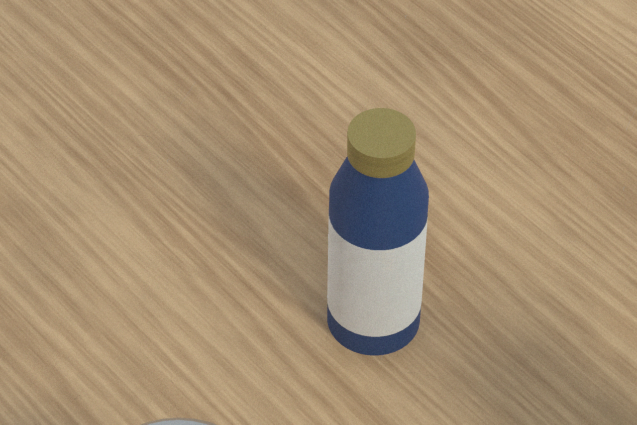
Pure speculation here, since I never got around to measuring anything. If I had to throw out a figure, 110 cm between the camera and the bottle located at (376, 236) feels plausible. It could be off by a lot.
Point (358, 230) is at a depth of 92 cm.
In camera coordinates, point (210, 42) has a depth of 112 cm.
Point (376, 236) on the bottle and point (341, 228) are 2 cm apart.
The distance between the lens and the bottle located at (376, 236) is 92 cm.
